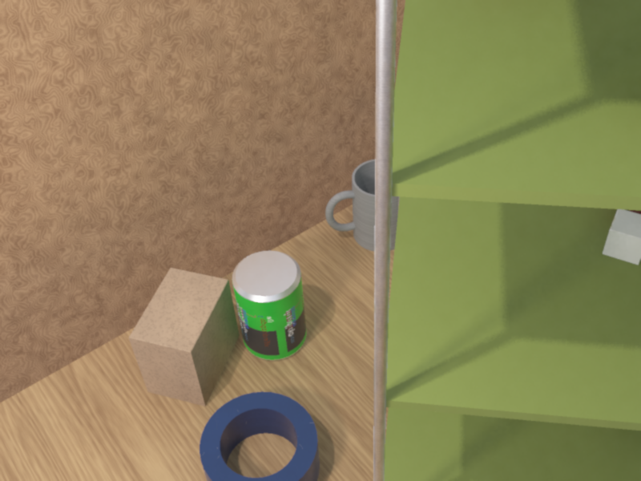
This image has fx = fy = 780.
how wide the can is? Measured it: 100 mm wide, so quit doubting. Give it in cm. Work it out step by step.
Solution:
Real size = 10.0 cm (from the question)
There's nothing to calculate: the width is 10.0 cm.
